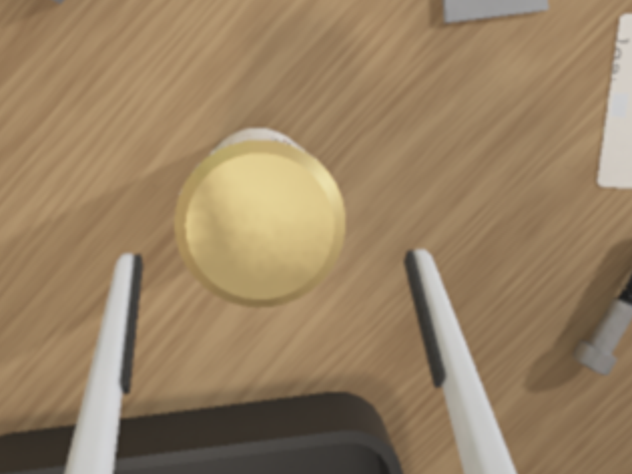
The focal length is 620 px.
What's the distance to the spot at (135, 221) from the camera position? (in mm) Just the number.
315
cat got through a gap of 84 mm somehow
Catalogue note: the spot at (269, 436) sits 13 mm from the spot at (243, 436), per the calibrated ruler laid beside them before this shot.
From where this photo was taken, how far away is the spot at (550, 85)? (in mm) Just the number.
320
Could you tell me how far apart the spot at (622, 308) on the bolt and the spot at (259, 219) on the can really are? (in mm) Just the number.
228
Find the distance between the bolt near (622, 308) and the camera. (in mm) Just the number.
332
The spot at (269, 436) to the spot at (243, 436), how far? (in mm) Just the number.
13
